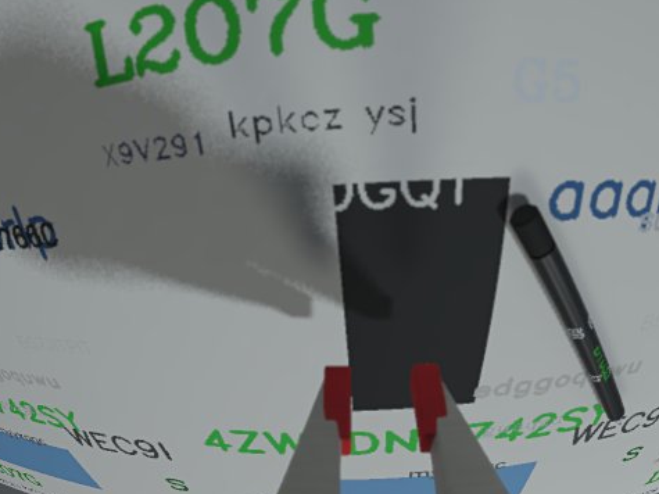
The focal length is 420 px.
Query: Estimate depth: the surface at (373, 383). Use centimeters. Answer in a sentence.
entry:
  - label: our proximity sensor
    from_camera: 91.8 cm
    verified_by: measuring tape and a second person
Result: The depth of the surface at (373, 383) is 13.6 cm.
